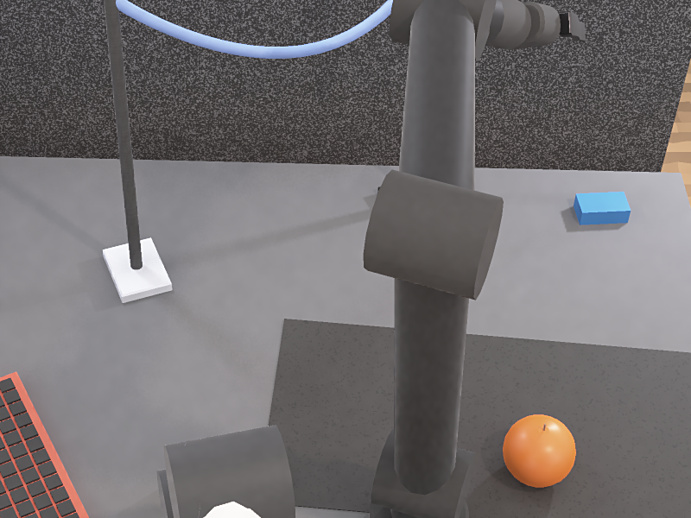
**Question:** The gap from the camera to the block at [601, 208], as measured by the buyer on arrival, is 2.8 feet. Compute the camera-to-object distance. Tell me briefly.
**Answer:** No need to estimate: it's 2.8 feet.

